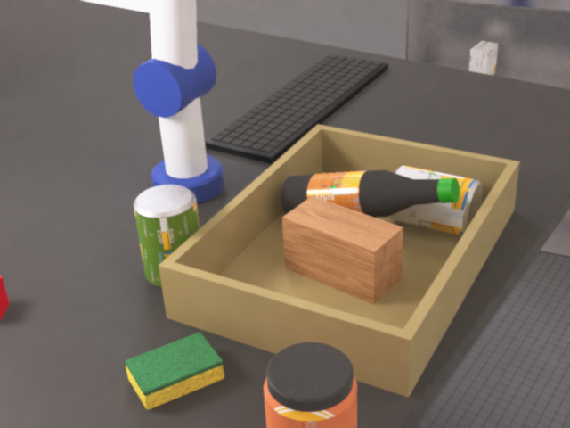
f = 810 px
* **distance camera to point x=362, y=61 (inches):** 62
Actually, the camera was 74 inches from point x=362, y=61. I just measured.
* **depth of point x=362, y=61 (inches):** 74
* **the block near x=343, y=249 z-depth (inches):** 44
